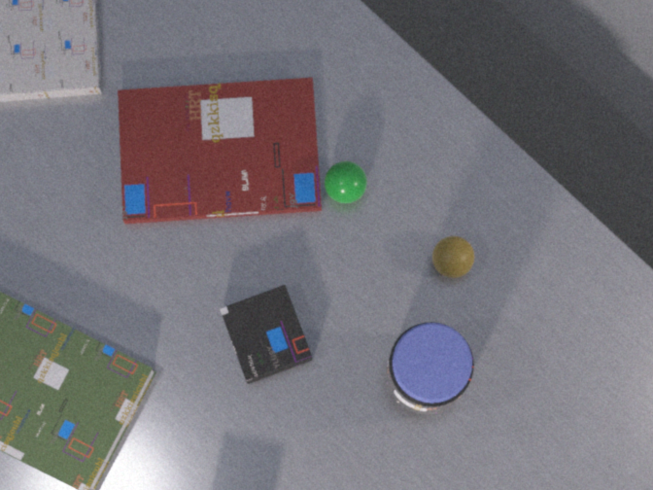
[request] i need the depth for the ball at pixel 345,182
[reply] roughly 1.5 metres
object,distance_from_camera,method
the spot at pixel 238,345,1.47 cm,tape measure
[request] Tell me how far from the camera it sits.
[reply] 1.47 cm can't be right. It looks like about 1.47 metres.
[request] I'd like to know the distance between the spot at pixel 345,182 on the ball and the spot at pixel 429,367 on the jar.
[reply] roughly 0.22 metres
